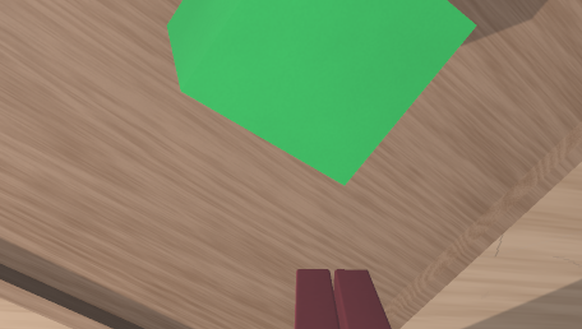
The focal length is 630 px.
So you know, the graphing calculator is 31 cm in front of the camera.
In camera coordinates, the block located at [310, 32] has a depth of 14.7 cm.
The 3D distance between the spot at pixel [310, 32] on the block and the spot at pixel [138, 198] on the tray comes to 9.8 cm.
